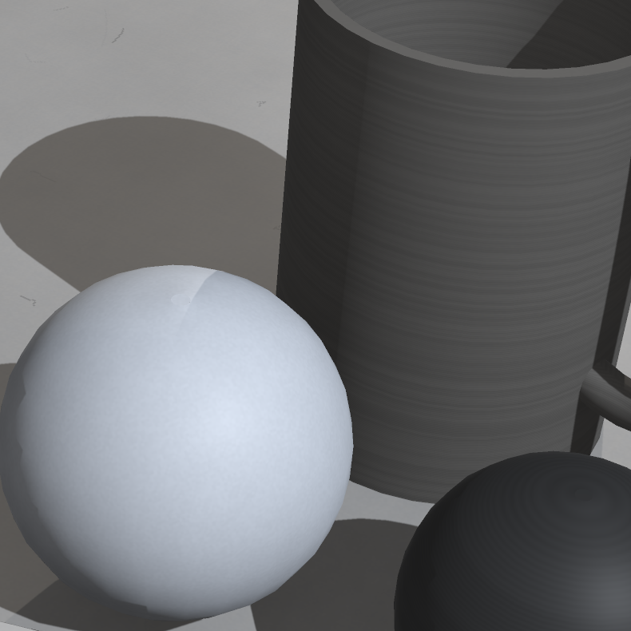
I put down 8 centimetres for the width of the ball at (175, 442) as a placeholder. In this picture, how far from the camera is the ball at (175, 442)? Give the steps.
Actual span ≈ 6.4 cm
Opposite edges: (49, 317), (300, 567)
Span in the image = sqrt((300 - 49)^2 + (567 - 317)^2) = 354 px
Focal length ≈ 1770 px
Distance from the camera = focal length * actual span / span in the image = 1770 * 6.4 / 354 = 32.0 cm
